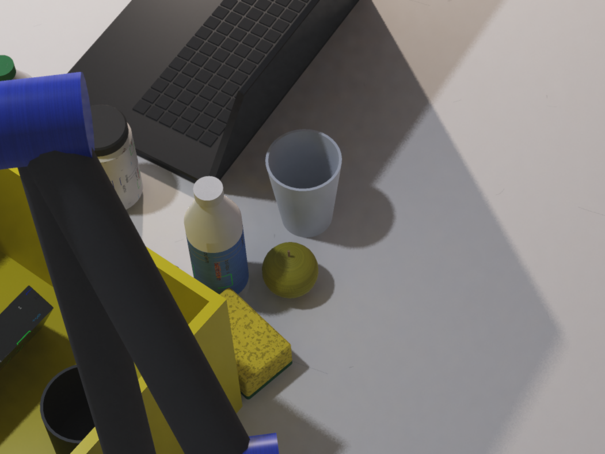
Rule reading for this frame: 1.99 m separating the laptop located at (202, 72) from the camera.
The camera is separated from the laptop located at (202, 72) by 1.99 m.
